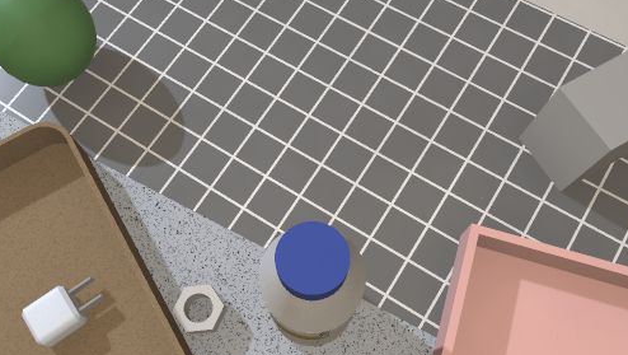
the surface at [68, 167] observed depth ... 342 millimeters
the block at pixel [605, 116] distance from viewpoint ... 296 millimeters
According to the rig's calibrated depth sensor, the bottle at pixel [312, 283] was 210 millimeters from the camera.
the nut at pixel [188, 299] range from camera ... 306 millimeters
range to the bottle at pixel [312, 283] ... 210 millimeters
